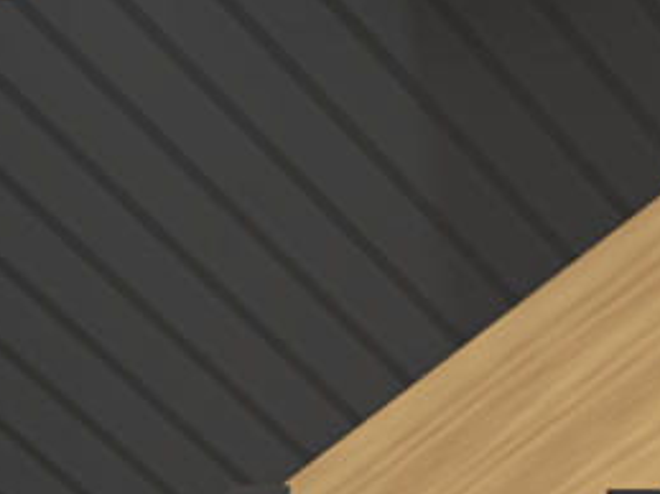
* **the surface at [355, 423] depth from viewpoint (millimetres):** 332
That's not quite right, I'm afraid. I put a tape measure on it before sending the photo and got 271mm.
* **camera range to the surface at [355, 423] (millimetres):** 271
